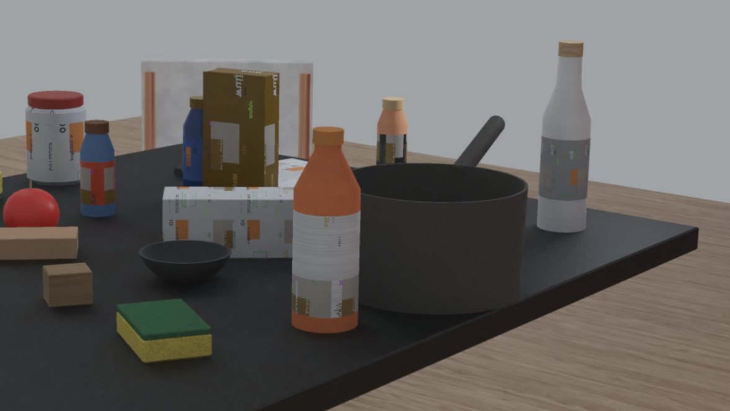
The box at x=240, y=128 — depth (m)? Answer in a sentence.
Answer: The distance from the camera to the box at x=240, y=128 is 1.9 meters.
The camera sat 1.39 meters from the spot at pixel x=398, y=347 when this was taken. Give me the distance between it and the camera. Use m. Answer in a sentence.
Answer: Seen from the camera, the spot at pixel x=398, y=347 lies at a depth of 1.39 meters.
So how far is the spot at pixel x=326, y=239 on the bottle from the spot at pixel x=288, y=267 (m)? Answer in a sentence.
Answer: Measured in 3D, the distance from the spot at pixel x=326, y=239 on the bottle to the spot at pixel x=288, y=267 is 0.25 meters.
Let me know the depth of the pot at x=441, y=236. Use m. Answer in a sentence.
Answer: The range from the camera to the pot at x=441, y=236 is 1.48 meters.
